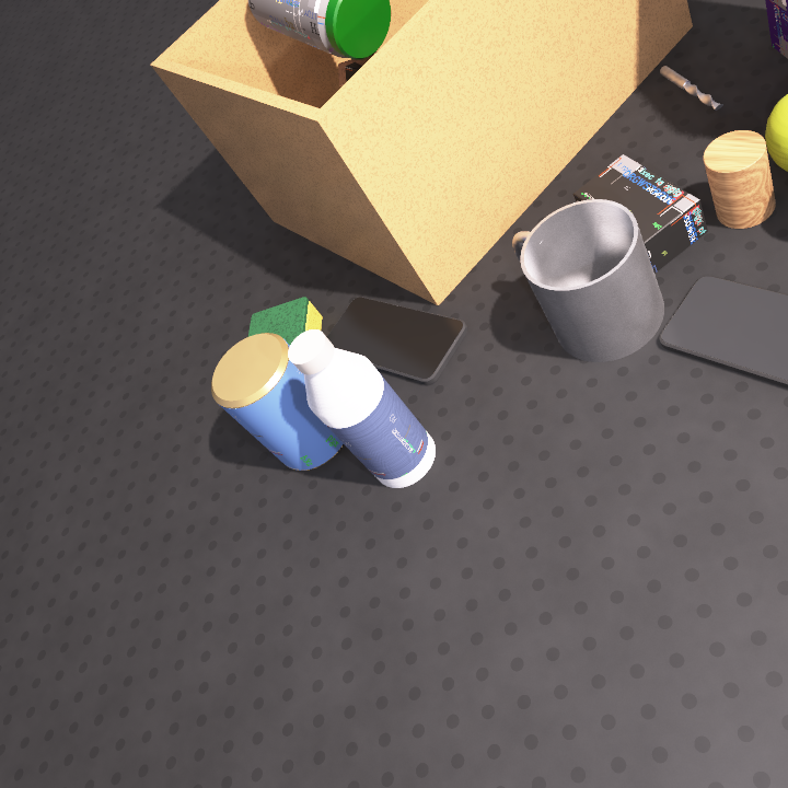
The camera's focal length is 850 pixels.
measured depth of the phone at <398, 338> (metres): 0.78
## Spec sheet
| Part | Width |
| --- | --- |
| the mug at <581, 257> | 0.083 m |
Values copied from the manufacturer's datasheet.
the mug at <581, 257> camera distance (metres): 0.68
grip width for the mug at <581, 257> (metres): 0.083
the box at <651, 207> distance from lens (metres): 0.673
